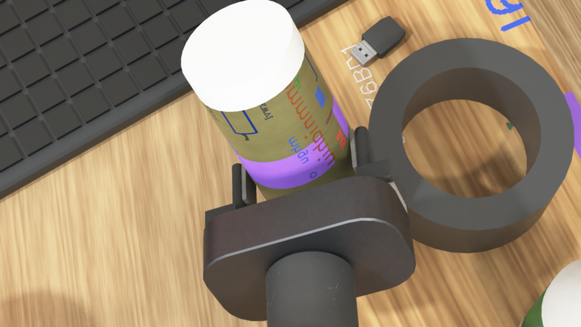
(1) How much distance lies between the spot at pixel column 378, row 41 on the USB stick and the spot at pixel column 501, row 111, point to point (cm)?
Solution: 8.4 cm
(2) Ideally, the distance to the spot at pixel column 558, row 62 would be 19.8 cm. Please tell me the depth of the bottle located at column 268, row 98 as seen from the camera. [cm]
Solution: 55.4 cm
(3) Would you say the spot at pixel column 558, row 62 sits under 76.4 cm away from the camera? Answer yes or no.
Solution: no
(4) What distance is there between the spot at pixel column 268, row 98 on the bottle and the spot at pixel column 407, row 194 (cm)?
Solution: 13.8 cm
